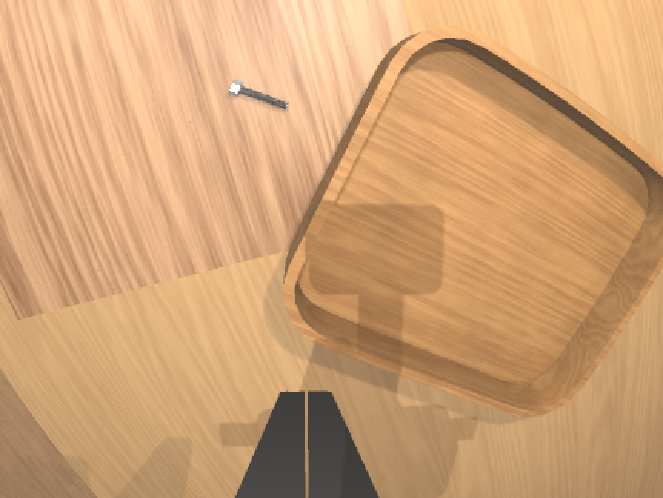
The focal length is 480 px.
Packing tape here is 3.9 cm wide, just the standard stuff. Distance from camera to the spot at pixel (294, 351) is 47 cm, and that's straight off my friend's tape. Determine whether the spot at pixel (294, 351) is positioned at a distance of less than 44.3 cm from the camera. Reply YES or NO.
NO

